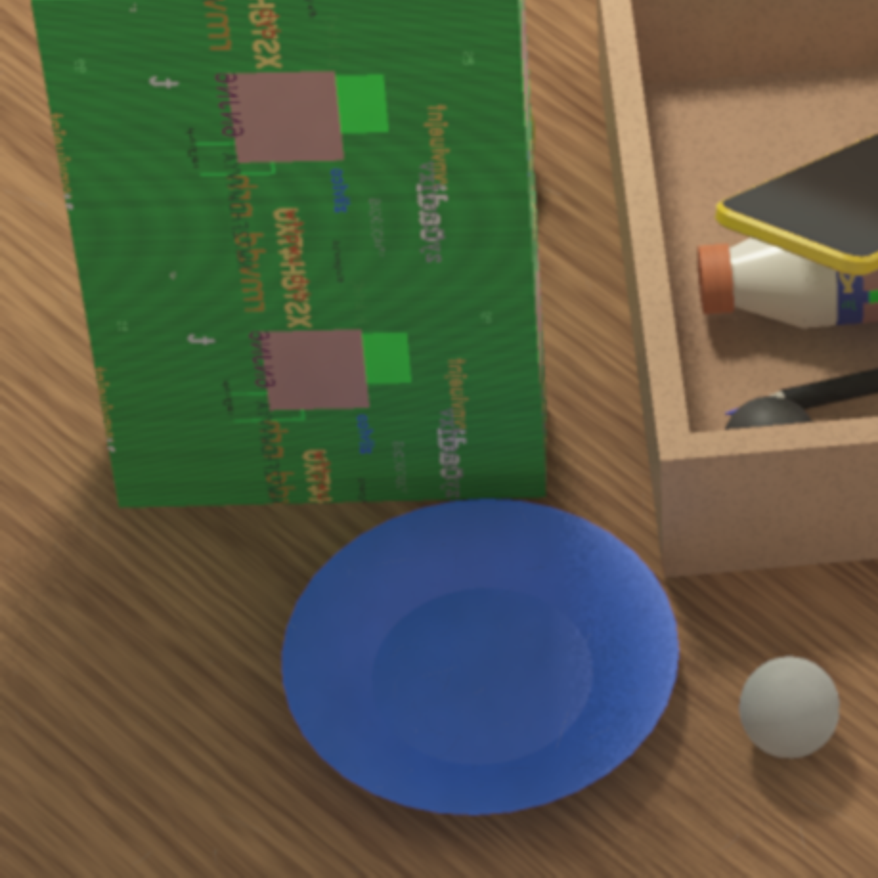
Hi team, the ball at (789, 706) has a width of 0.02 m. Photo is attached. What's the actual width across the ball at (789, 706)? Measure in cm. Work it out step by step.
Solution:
Actual size = 2.0 cm (your figure)
There's nothing to calculate: the width is 2.0 cm.
